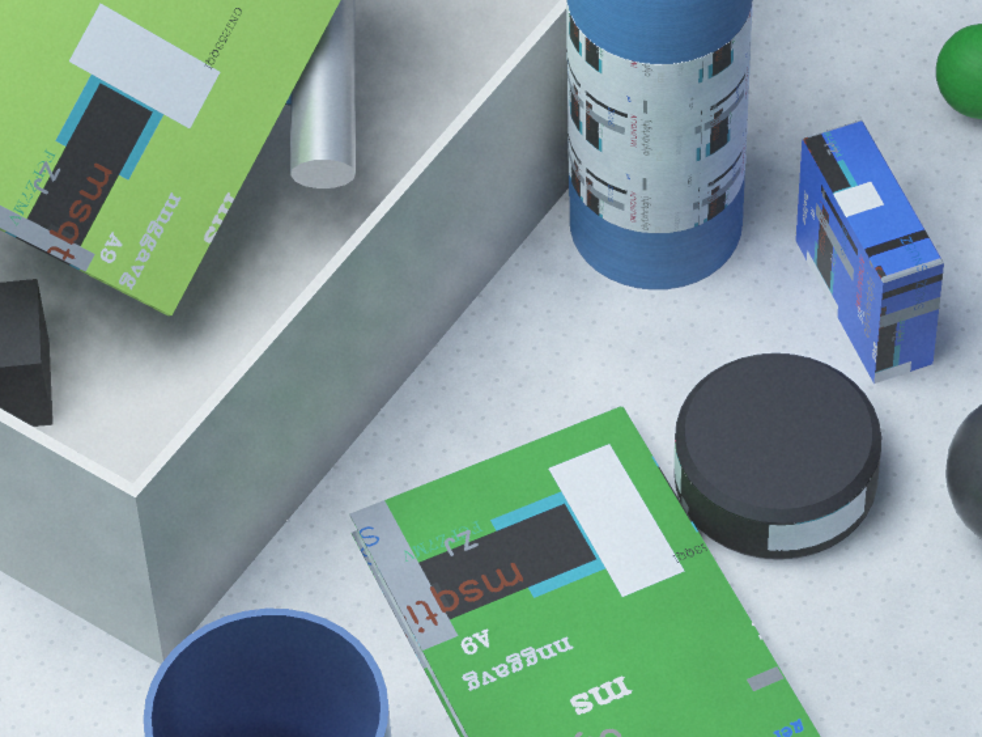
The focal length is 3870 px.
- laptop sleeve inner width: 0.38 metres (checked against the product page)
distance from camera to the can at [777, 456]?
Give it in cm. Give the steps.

Physical span ~ 8.3 cm
Opposite edges: (675, 456), (879, 456)
Span in pixels = 879 - 675 = 204 px
Distance from the camera = focal length * physical span / span in pixels = 3870 * 8.3 / 204 = 157.5 cm
